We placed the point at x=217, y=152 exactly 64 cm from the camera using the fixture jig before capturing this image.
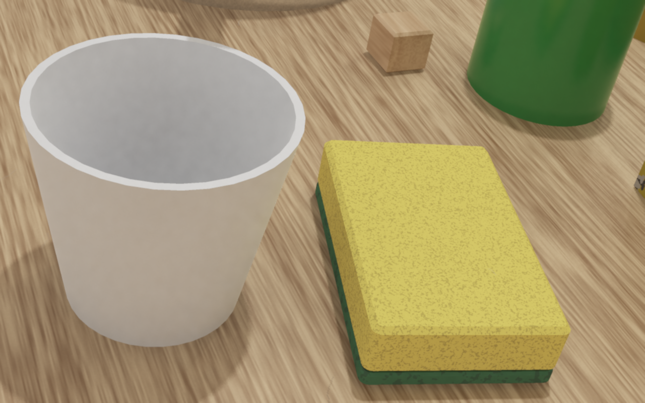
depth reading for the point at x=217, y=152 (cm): 64
